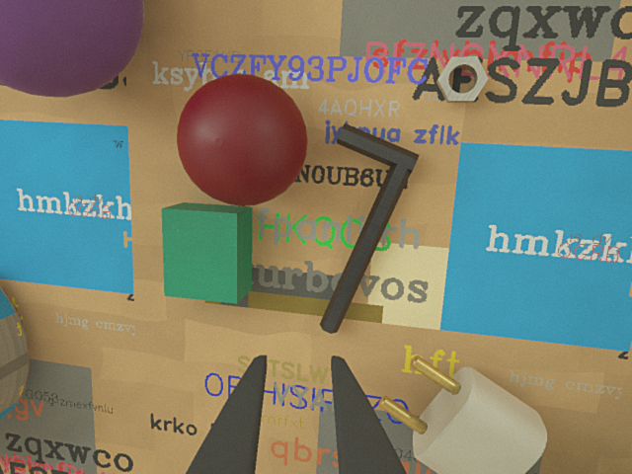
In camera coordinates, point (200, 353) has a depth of 185 millimetres.
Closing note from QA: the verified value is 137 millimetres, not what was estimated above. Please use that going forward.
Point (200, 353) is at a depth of 137 millimetres.
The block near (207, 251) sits 117 millimetres from the camera.
